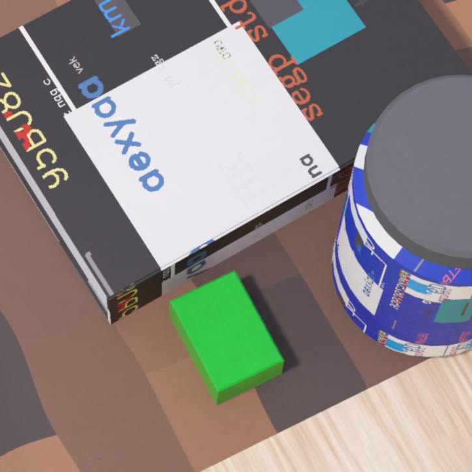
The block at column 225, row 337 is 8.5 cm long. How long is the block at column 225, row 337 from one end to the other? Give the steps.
Actual size = 8.5 cm (your figure)
No estimate is needed, so the answer is 8.5 cm.
